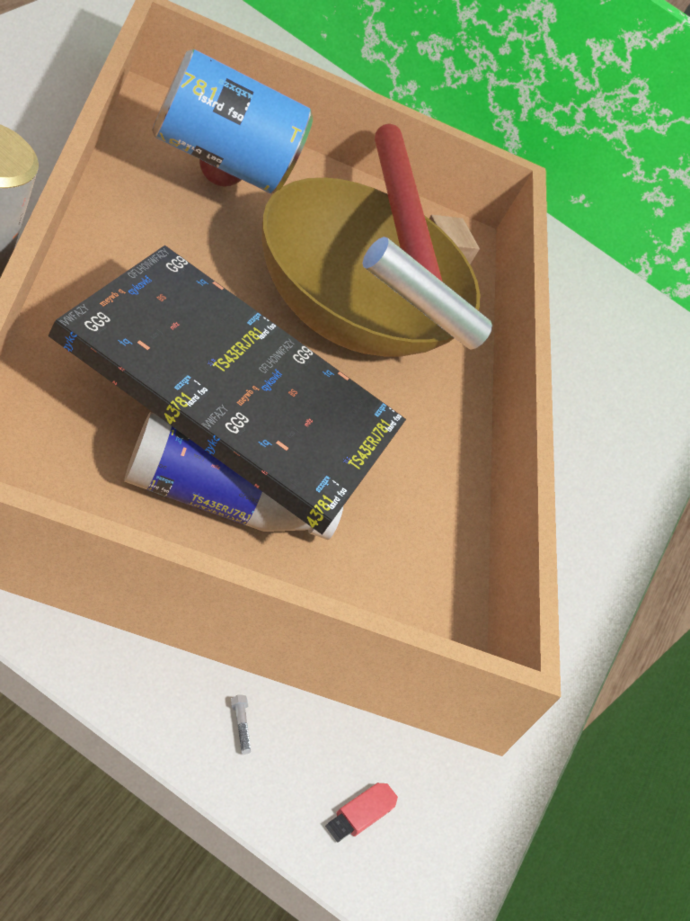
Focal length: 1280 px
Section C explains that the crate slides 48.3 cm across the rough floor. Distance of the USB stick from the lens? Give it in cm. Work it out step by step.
Actual size ≈ 1.7 cm
Edges: (353, 799), (370, 824)
Apparent size = sqrt((370 - 353)^2 + (824 - 799)^2) = 30 px
Depth = focal length * actual size / apparent size = 1280 * 1.7 / 30 = 72.5 cm
